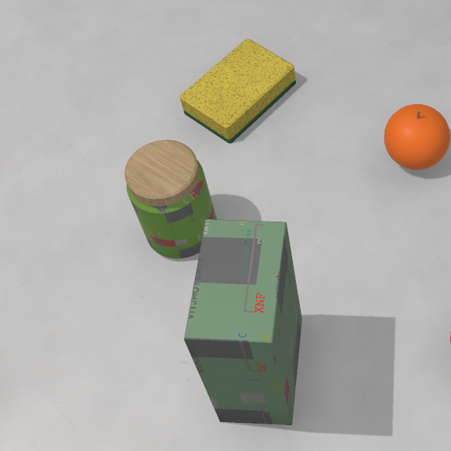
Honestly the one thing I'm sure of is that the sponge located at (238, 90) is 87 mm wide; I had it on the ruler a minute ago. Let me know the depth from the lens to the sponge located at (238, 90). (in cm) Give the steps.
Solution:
True size ~ 8.7 cm (given)
Opposite edges: (216, 65), (261, 114)
Size in the image = sqrt((261 - 216)**2 + (114 - 65)**2) = 67 px
Focal length ~ 860 px
Distance = focal length * true size / size in the image = 860 * 8.7 / 67 = 111.7 cm
